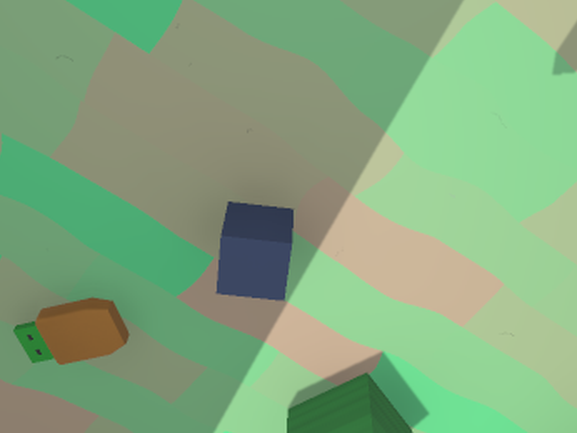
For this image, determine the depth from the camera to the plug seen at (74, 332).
8.9 inches.
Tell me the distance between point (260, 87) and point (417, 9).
1.8 inches.
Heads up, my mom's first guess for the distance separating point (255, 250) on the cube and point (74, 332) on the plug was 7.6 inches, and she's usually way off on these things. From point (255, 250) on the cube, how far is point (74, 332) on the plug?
2.8 inches.
